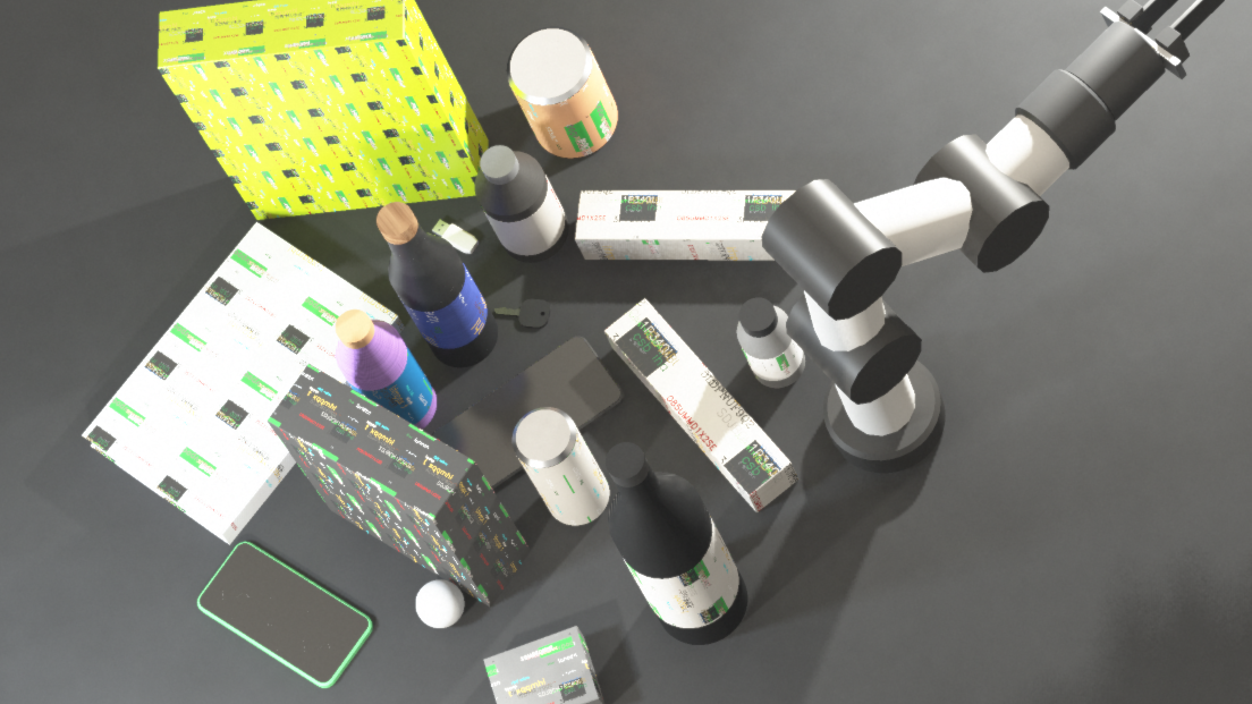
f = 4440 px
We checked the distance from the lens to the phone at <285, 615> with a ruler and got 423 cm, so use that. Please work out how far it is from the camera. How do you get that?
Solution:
Depth ≈ 423.0 cm (your figure)
Answer: 423.0 cm
